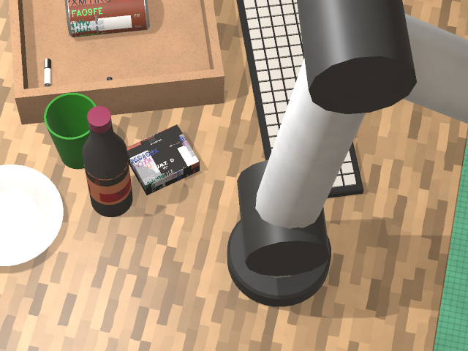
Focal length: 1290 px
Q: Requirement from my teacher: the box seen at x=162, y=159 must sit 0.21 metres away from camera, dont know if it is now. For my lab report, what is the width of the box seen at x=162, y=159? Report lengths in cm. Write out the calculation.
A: Distance from the camera ~ 184.7 cm
Endpoints: (133, 172), (190, 146)
Size in pixels = sqrt((190 - 133)**2 + (172 - 146)**2) = 63 px
Actual size = distance from the camera * size in pixels / focal length = 184.7 * 63 / 1290 = 9.0 cm
